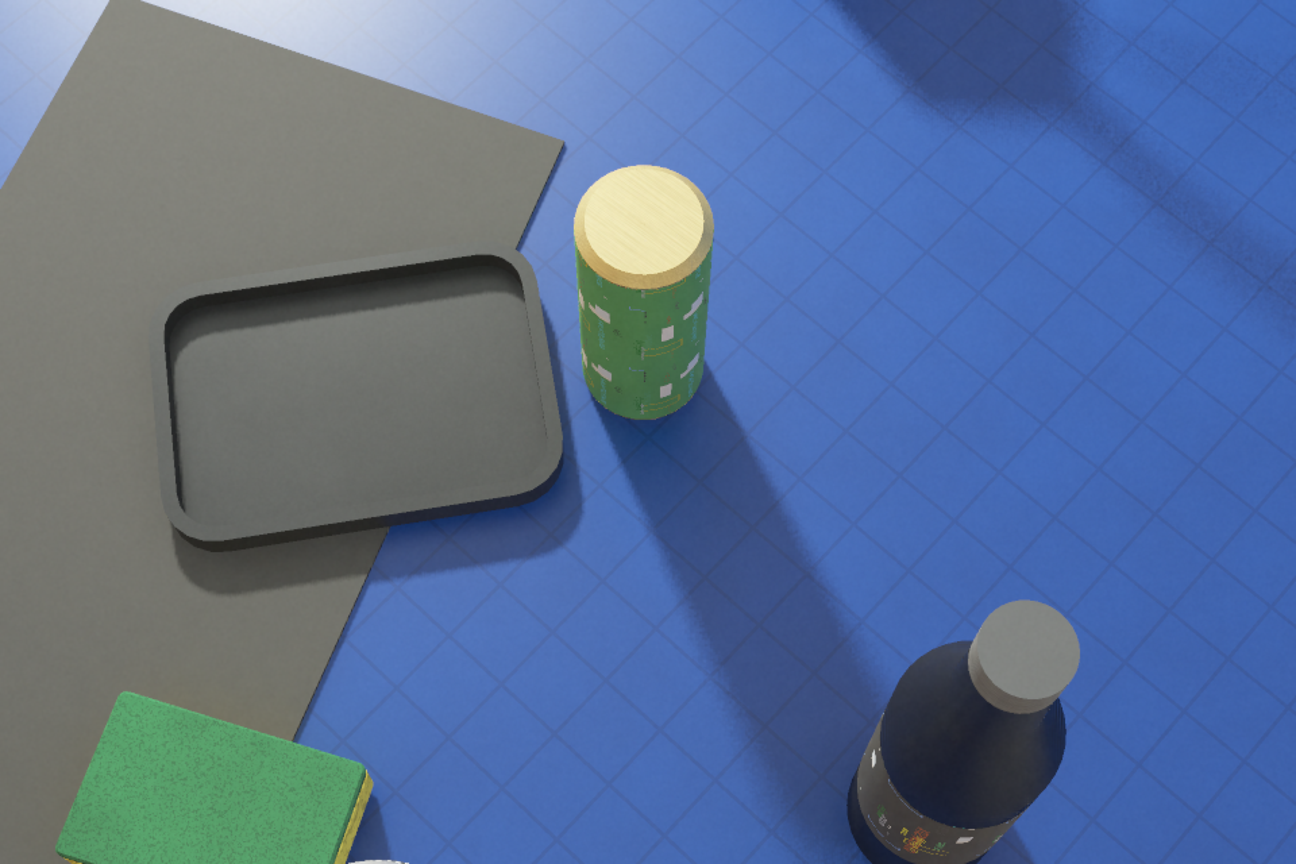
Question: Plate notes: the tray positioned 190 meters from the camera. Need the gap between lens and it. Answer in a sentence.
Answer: Roughly 0.843 meters. The 190 meters figure must have the wrong number or unit.

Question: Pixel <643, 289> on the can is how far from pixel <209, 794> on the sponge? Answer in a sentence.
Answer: I get 0.257 meters.

